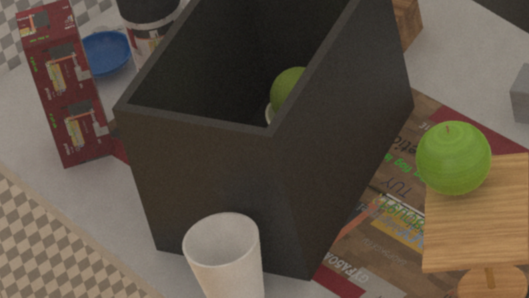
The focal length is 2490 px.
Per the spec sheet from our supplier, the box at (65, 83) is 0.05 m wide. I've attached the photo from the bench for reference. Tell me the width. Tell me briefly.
The box at (65, 83) measures 0.05 m across.

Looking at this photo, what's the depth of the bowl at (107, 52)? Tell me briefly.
The range from the camera to the bowl at (107, 52) is 2.38 m.

